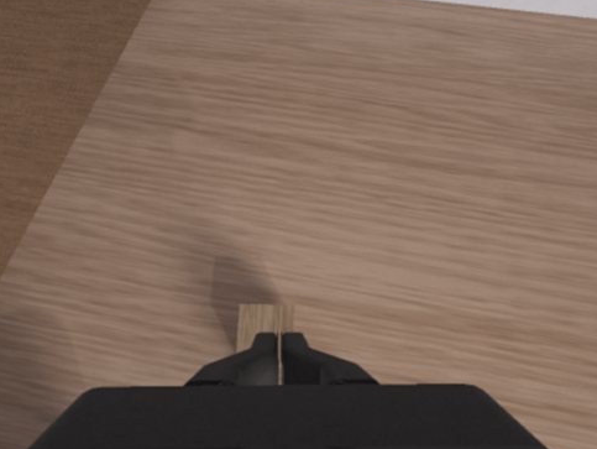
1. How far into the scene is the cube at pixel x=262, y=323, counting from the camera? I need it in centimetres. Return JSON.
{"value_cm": 28.4}
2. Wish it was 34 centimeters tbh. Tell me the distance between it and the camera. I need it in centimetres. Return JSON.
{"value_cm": 28.4}
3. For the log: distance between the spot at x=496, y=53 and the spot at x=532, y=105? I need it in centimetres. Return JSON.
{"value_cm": 10.3}
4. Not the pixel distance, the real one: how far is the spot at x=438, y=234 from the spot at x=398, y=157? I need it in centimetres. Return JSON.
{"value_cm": 10.7}
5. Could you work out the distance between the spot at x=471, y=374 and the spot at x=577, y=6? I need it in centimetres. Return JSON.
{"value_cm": 58.6}
